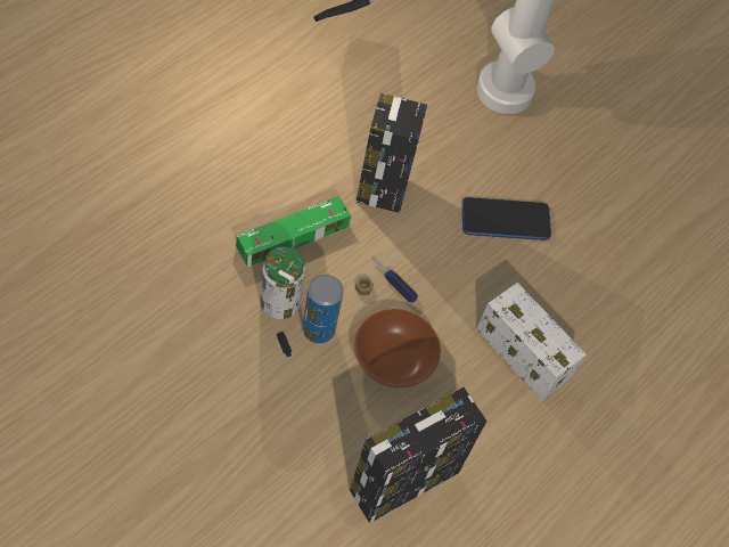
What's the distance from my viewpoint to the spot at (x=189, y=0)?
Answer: Looks like 2.14 m.
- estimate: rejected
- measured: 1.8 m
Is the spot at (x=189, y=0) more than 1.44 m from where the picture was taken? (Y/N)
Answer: Y
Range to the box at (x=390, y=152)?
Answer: It's 1.53 m away.
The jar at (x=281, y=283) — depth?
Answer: That's 1.46 m.
